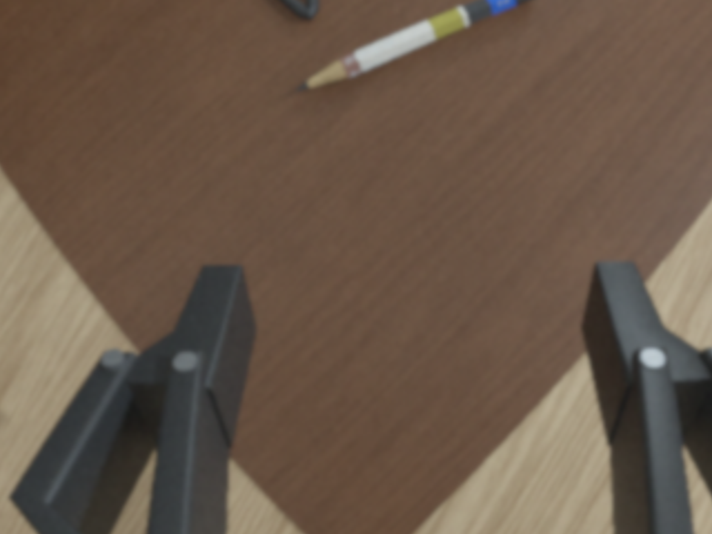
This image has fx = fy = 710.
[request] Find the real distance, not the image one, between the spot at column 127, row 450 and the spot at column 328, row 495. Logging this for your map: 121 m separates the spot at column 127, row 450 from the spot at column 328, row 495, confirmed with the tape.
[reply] About 121 millimeters, going by the photo. Is 121 m a typo?
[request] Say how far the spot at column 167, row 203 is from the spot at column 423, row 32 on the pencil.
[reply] Around 122 millimeters.
